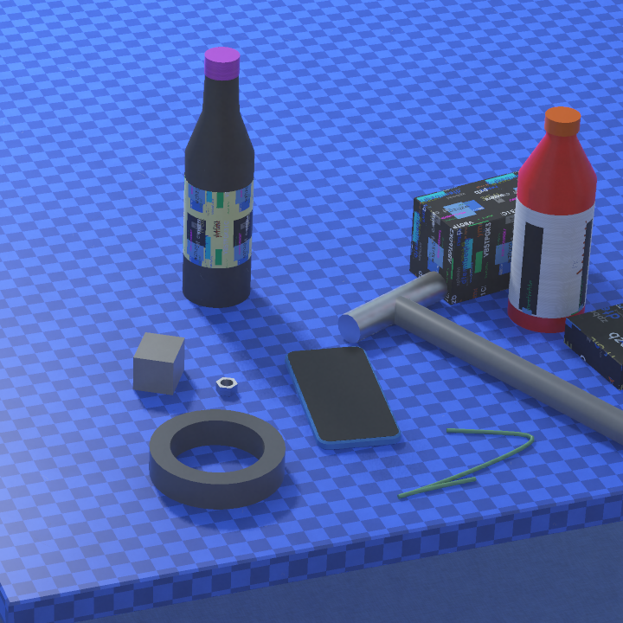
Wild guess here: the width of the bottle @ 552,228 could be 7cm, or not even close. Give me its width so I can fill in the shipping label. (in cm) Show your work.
Distance ≈ 270.5 cm
Edge pixels: (515, 216), (593, 223)
Size in the image = √((593 - 515)² + (223 - 216)²) = 78 px
Focal length ≈ 3170 px
True size = distance × size in the image / focal length = 270.5 × 78 / 3170 = 6.7 cm
